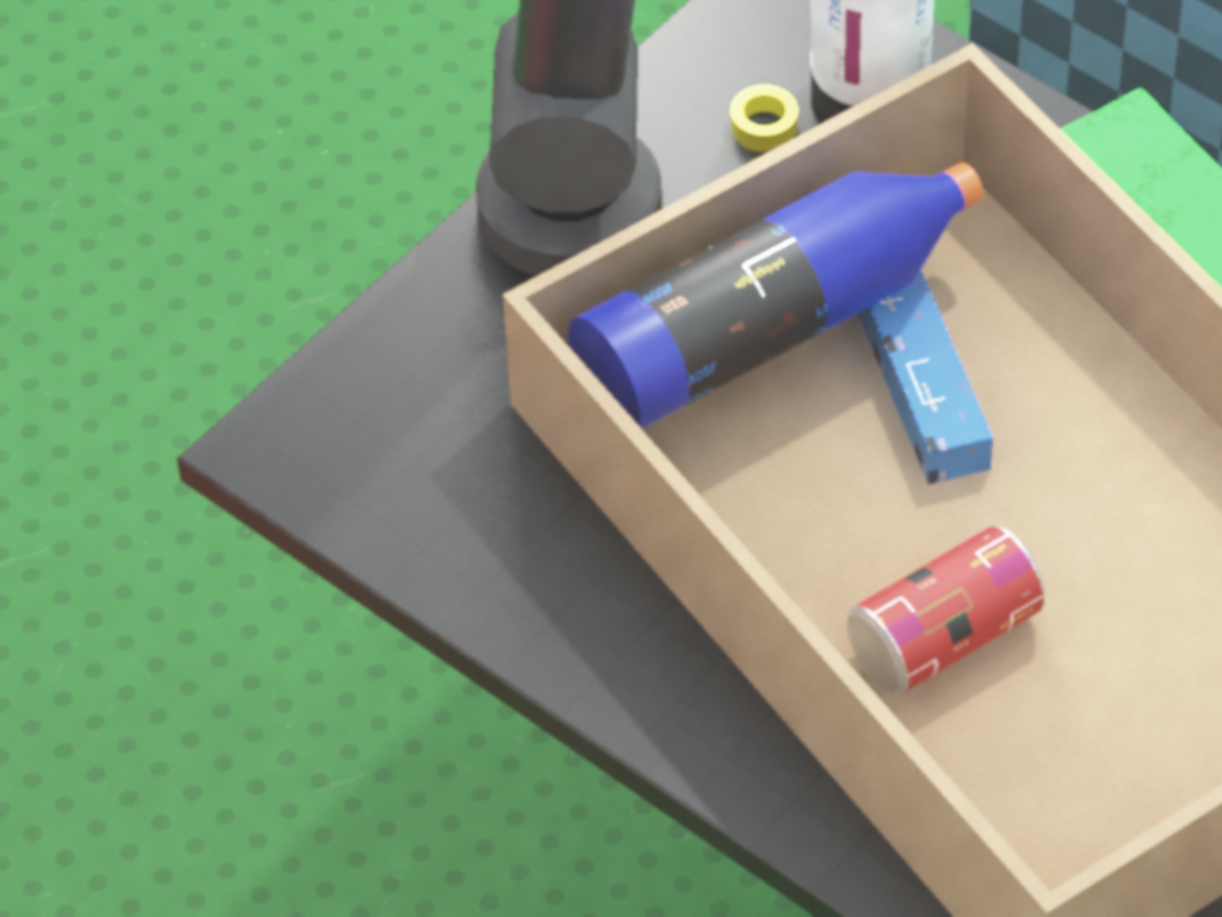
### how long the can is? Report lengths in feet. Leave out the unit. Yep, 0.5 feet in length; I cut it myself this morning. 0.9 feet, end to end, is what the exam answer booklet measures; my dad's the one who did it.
0.5

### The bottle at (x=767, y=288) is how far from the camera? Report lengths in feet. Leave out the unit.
11

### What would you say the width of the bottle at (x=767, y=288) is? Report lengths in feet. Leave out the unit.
0.3

